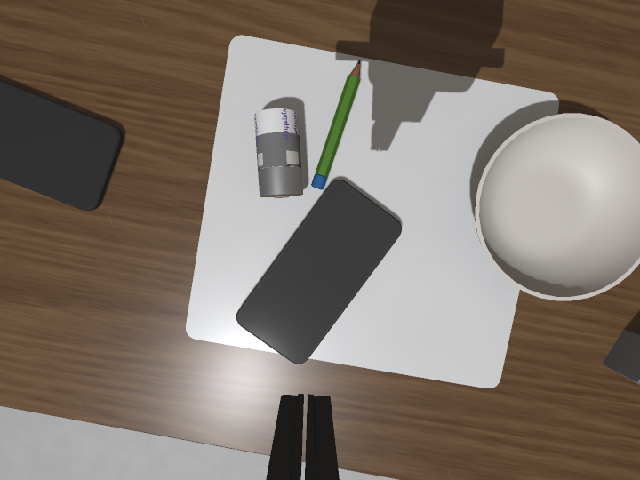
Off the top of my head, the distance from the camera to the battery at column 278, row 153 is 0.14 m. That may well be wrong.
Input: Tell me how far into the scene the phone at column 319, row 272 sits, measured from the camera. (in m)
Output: ~0.291 m
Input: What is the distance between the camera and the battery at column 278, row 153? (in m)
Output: ~0.26 m
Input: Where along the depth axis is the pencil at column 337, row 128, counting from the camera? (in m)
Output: ~0.282 m
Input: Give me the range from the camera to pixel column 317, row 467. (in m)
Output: ~0.064 m
